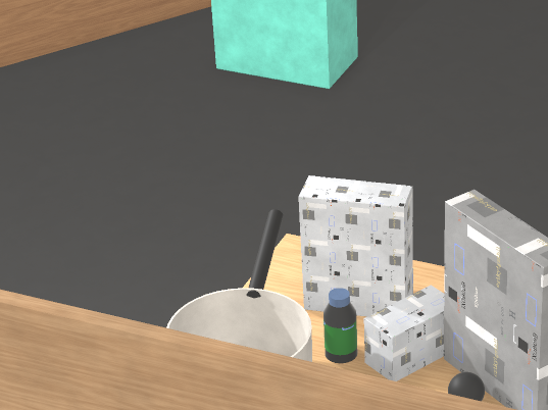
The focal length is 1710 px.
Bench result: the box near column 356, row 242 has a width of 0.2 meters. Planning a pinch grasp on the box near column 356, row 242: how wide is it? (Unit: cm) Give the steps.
Actual span = 20.0 cm, as given
Answer: 20.0 cm
